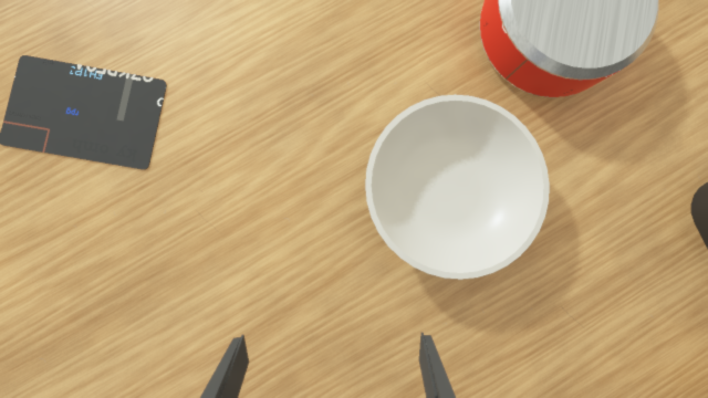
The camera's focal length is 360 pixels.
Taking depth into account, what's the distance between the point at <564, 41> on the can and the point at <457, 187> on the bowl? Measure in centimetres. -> 9 centimetres
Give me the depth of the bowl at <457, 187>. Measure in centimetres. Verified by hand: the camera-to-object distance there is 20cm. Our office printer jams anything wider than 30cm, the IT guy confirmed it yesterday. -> 20 centimetres
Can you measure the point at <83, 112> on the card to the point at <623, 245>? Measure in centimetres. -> 31.4 centimetres
